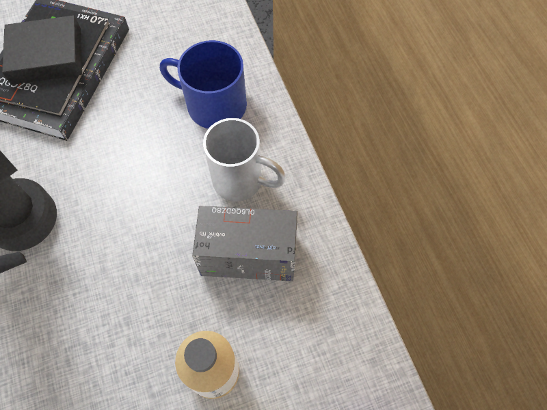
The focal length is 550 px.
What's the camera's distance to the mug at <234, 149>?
~72.2 cm
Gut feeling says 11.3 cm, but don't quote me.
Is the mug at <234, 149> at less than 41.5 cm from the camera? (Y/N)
N
